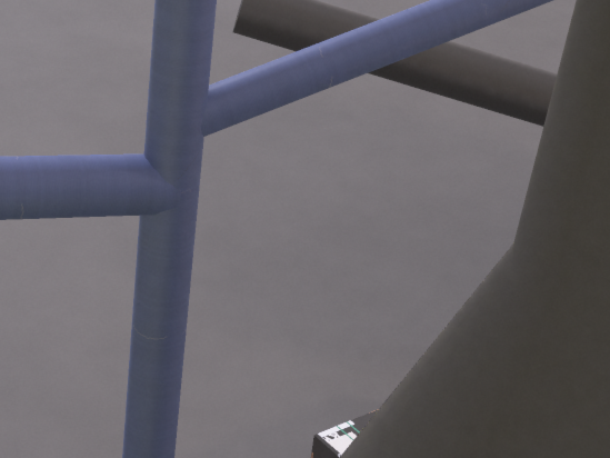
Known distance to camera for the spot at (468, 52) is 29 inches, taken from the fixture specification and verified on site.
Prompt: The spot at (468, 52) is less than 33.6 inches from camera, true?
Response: yes

